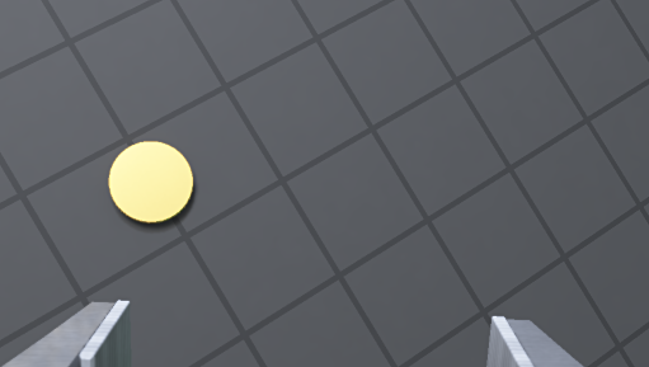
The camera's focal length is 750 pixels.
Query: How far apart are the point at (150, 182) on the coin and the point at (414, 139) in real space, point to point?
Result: 0.065m.
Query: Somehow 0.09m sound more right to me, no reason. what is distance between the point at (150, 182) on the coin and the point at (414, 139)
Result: 0.065m.
